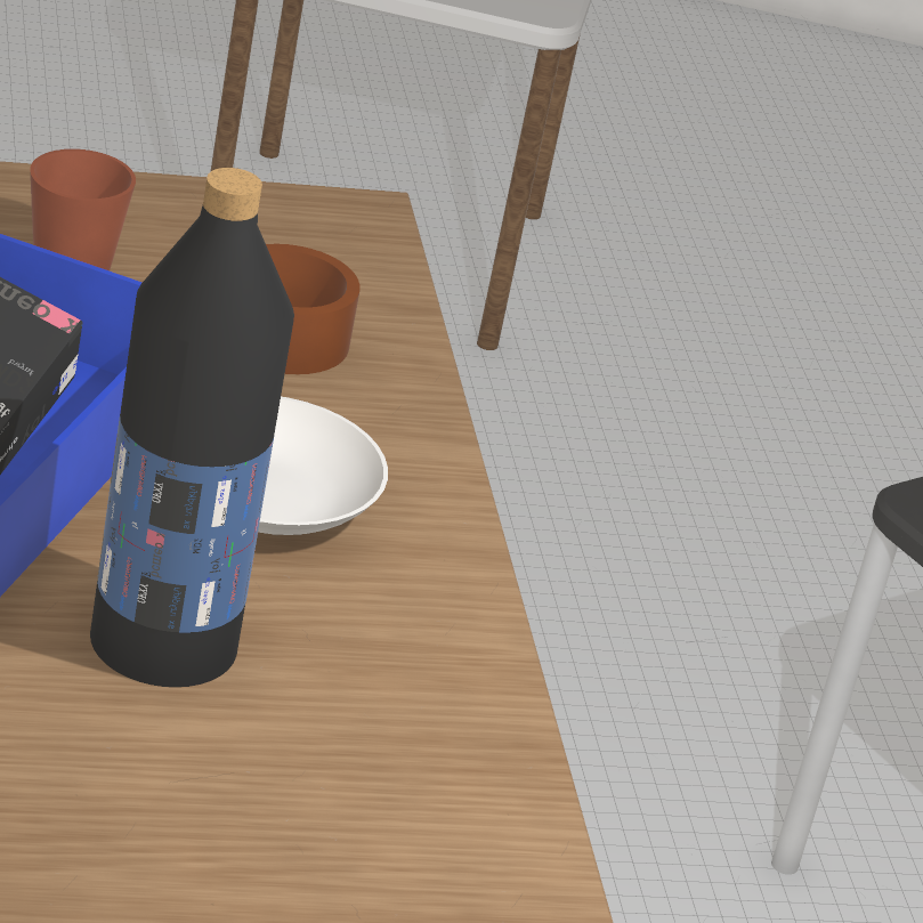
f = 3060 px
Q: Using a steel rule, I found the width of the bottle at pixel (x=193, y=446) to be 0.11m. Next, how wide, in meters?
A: 0.11m
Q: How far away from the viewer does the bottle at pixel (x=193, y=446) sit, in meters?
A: 2.16m
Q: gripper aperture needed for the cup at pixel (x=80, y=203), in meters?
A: 0.09m
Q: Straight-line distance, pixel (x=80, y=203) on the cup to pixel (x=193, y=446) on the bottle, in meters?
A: 0.56m
